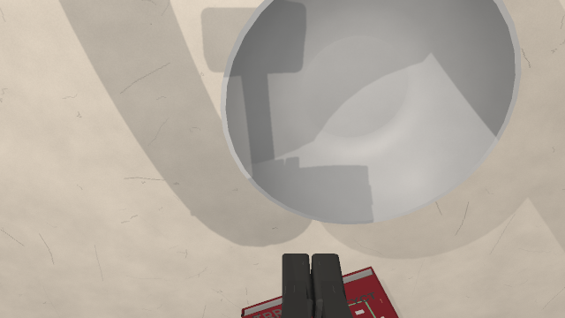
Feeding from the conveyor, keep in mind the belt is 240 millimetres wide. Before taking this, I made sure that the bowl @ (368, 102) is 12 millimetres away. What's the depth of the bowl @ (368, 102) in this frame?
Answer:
About 236 millimetres, going by the photo. Is 12 millimetres a typo?
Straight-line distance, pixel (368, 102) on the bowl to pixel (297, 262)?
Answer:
Straight line: 149 millimetres.
